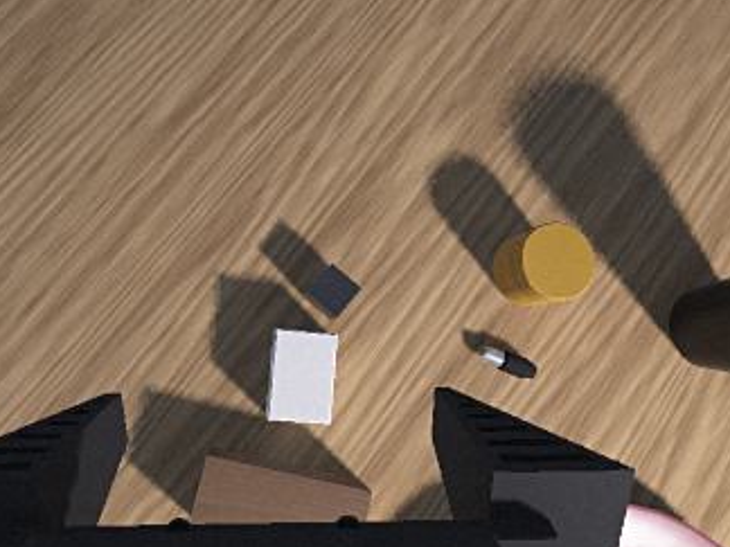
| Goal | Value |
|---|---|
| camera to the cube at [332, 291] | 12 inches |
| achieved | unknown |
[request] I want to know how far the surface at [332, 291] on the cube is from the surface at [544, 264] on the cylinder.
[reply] 4.9 inches
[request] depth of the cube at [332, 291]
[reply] 12.7 inches
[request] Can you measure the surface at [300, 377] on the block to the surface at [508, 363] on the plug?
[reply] 5.1 inches
